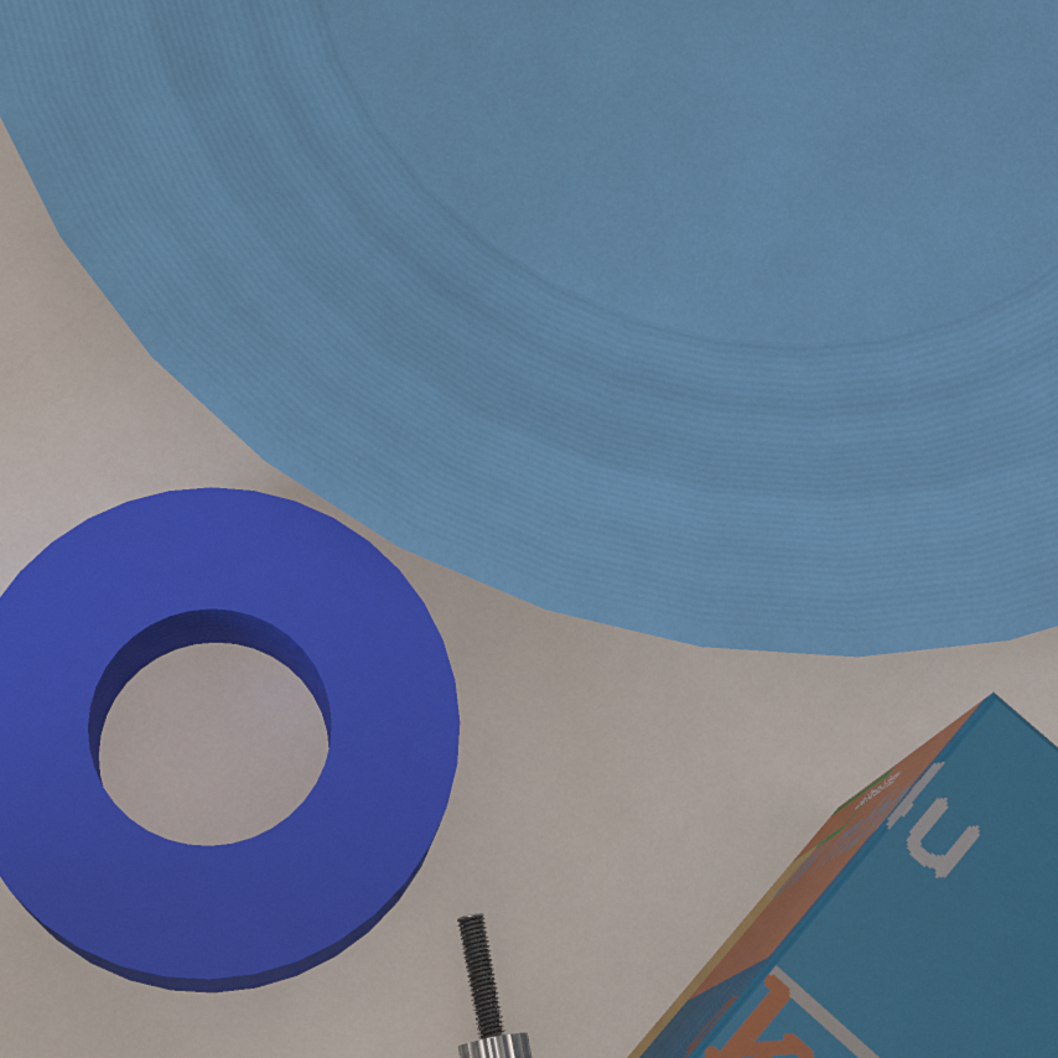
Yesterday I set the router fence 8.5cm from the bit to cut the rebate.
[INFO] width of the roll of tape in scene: 6.6cm.
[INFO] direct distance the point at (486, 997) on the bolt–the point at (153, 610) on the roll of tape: 6.9cm.
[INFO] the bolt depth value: 30.9cm.
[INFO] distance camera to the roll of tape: 30.6cm.
